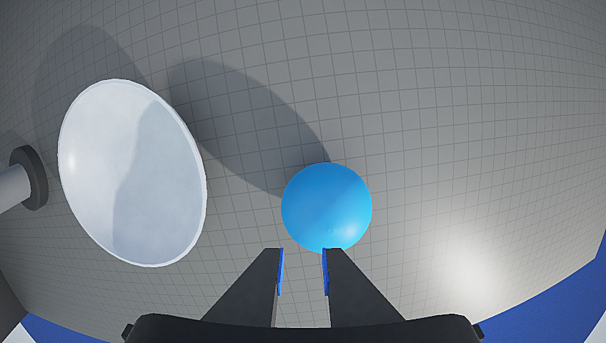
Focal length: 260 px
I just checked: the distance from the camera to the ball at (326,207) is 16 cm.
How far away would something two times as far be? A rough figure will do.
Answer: 32 cm.
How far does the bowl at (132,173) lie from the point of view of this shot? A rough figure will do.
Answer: 22 cm.
